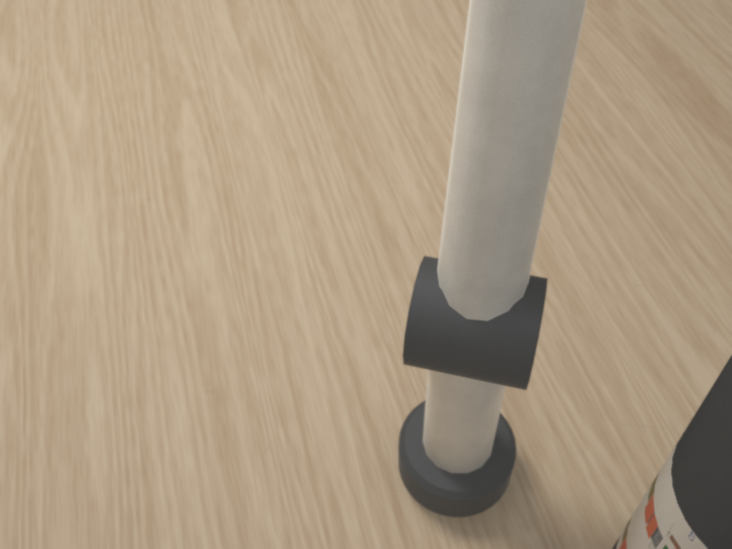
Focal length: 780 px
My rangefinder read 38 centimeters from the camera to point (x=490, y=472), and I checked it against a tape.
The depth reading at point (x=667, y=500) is 28 centimeters.
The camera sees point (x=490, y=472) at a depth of 38 centimeters.
